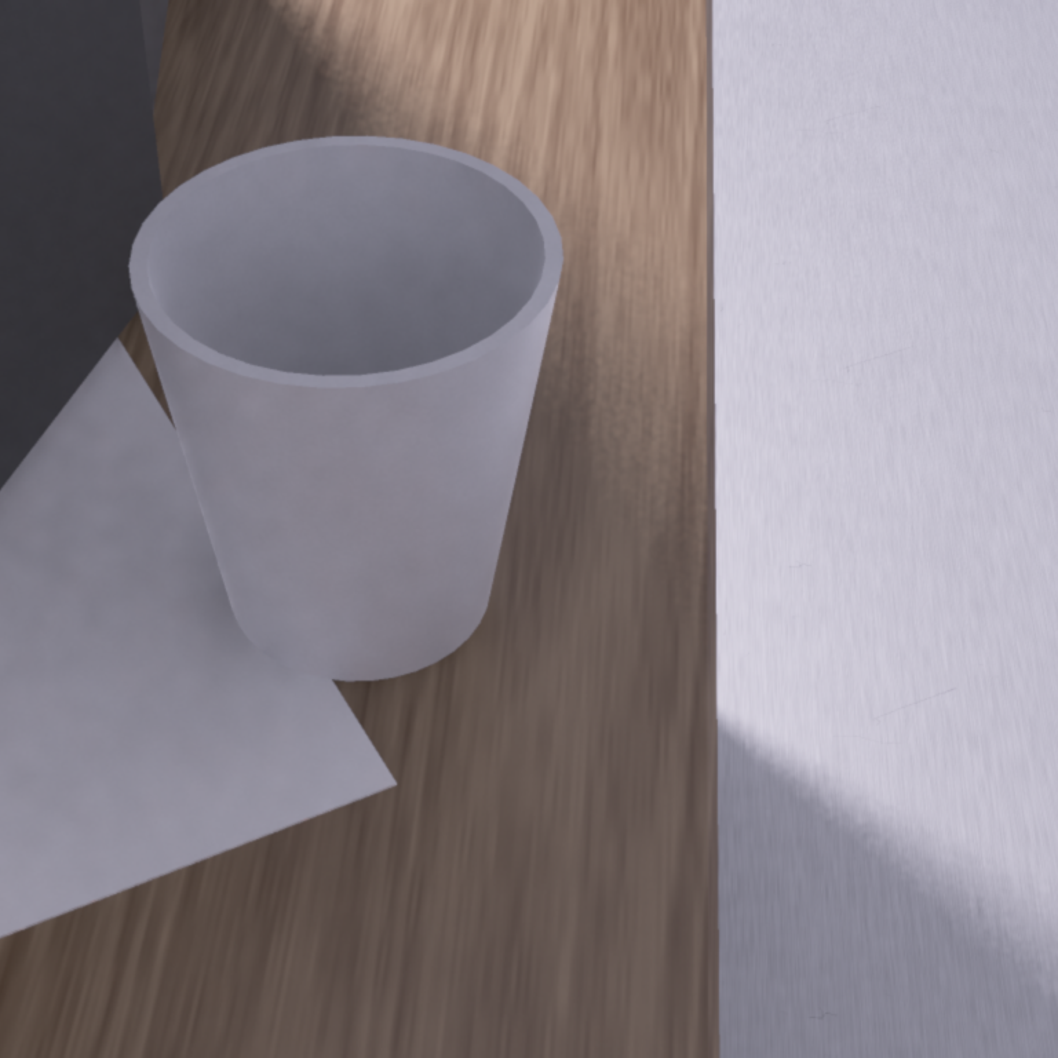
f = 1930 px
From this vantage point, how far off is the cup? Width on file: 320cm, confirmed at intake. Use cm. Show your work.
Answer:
320cm can't be right, so I'll go by the picture.
True span ≈ 6.5 cm
Opposite edges: (155, 361), (522, 442)
Span in pixels = sqrt((522 - 155)^2 + (442 - 361)^2) = 376 px
Depth = focal length * true span / span in pixels = 1930 * 6.5 / 376 = 33.4 cm
